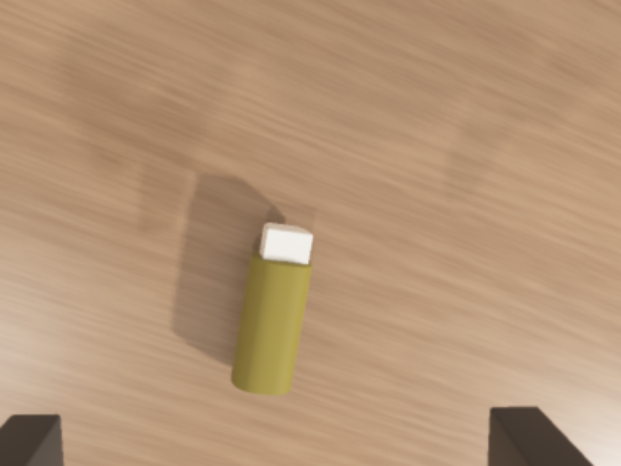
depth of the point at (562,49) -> 20.2 centimetres
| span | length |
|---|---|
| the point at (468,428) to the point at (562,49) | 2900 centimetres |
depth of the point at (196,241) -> 18.6 centimetres
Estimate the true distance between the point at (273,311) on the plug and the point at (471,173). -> 7.5 centimetres
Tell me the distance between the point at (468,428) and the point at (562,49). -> That 2900 centimetres doesn't fit this picture. I'd estimate 12.4 centimetres.
